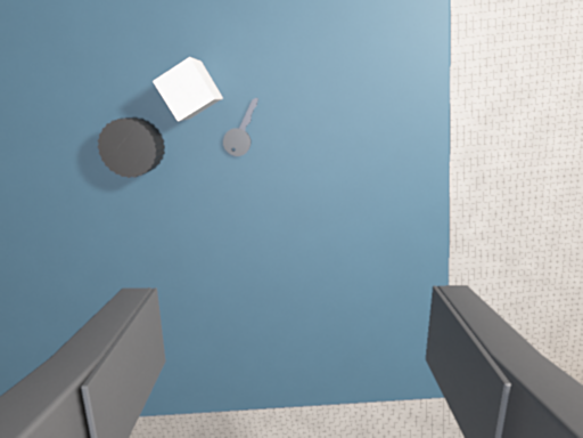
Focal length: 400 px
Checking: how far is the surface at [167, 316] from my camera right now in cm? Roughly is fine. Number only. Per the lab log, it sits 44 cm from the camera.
44
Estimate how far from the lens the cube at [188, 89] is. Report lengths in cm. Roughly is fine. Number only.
34
